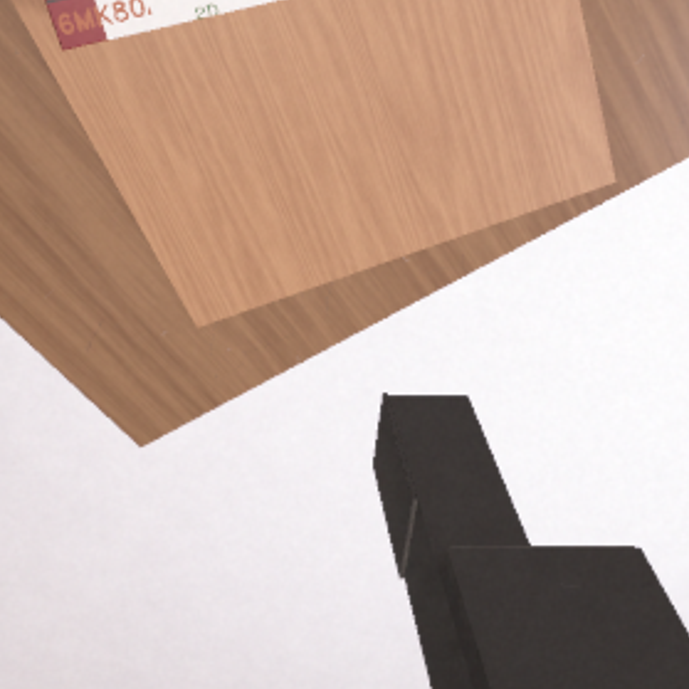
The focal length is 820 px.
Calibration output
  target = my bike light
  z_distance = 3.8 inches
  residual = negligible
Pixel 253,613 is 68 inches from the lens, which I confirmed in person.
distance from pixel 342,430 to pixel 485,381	9.8 inches
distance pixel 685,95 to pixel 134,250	11.3 inches
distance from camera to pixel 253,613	68 inches
